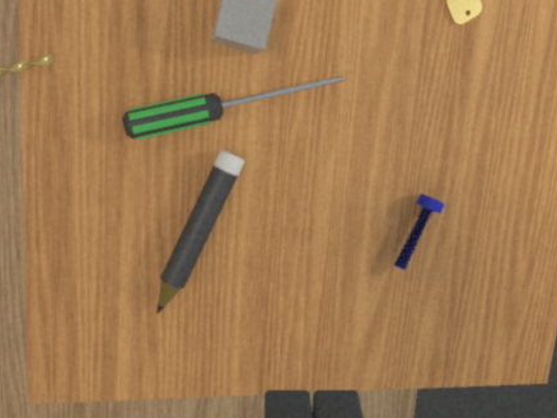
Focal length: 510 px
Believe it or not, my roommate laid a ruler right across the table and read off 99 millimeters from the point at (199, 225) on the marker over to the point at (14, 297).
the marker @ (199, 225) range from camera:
249 millimeters
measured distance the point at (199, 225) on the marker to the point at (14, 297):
99 millimeters
